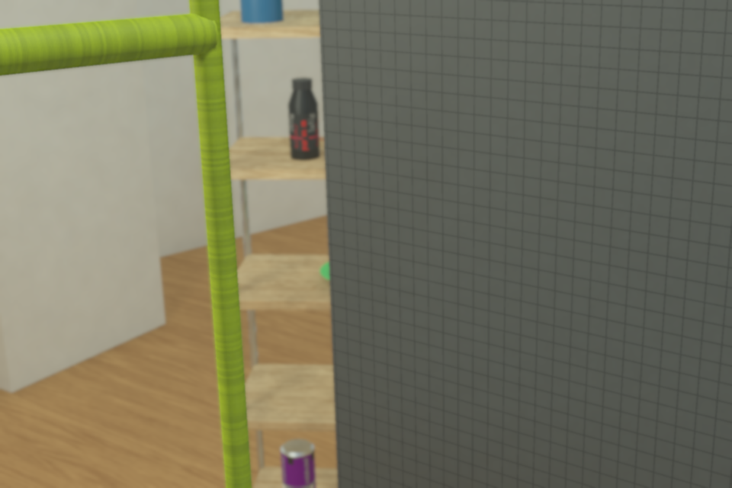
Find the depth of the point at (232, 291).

0.38 m.

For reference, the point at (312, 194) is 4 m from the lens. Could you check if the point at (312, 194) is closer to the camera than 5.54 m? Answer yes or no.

Yes.

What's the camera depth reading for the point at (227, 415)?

0.39 m.

